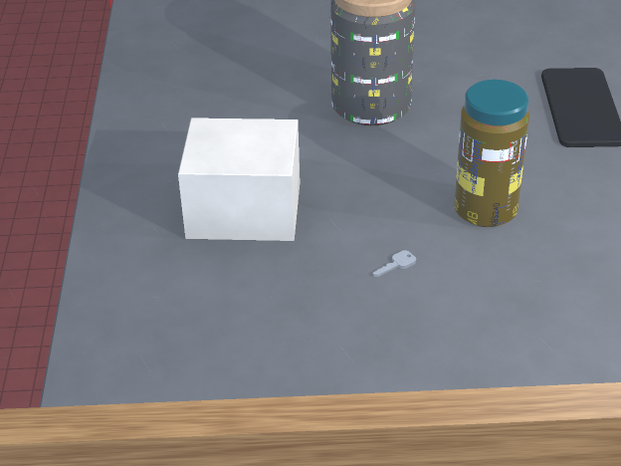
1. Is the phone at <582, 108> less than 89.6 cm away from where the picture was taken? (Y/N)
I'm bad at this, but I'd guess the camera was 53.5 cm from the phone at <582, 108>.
N
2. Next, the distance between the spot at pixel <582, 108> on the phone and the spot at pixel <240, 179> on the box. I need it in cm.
41.2 cm
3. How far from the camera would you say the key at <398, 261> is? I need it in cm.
108.1 cm
